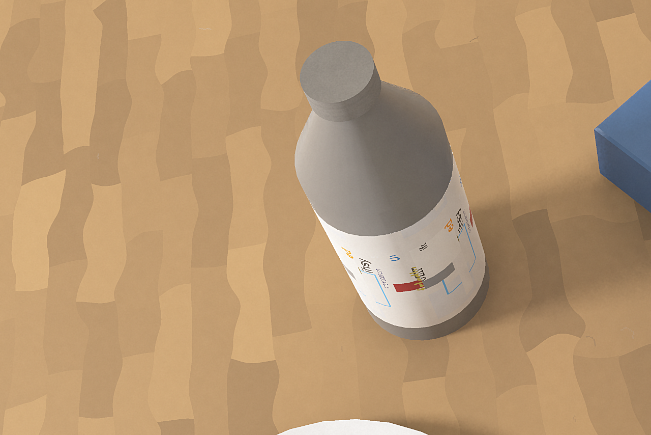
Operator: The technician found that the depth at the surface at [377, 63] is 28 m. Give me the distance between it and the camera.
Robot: It looks closer to 27.7 inches, so I'd double-check that 28 m.
